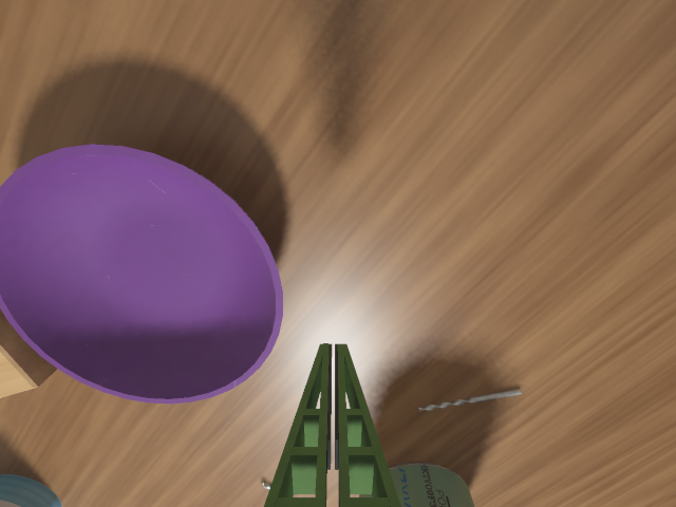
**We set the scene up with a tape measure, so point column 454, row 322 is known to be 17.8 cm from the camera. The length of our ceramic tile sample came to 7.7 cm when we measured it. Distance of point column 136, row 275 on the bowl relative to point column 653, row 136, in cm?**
23.3 cm

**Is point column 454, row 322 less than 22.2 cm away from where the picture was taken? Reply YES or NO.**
YES

